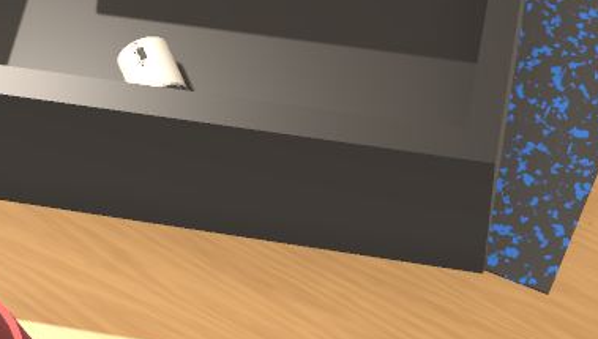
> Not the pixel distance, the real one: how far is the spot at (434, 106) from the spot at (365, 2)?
My estimate is 68 mm.
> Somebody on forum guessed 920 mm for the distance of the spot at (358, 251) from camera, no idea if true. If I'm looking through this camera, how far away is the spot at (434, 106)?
Close to 672 mm.
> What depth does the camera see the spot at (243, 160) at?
Maybe 572 mm.
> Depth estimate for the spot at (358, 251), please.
The camera is 642 mm from the spot at (358, 251).
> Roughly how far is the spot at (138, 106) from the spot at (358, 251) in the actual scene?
Estimated: 143 mm.
